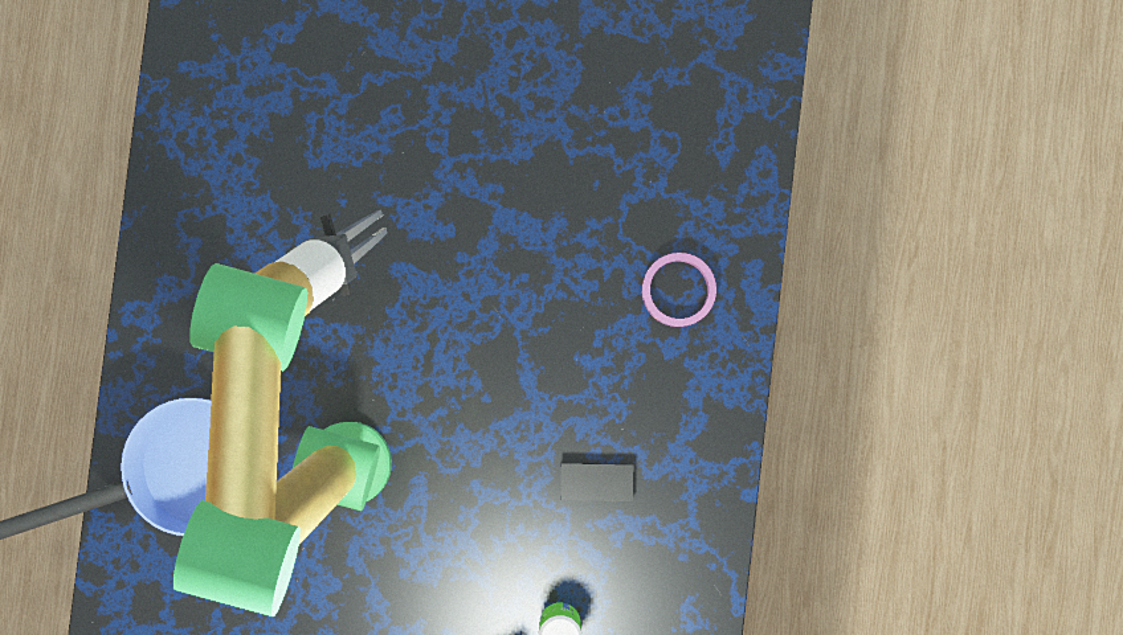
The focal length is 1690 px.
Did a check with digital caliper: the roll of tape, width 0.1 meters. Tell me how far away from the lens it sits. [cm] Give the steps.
Actual size = 10.0 cm (as stated)
Opposite edges: (642, 289), (715, 289)
Size in the image = 715 - 642 = 73 px
Distance from the camera = focal length × actual size / size in the image = 1690 × 10.0 / 73 = 231.5 cm
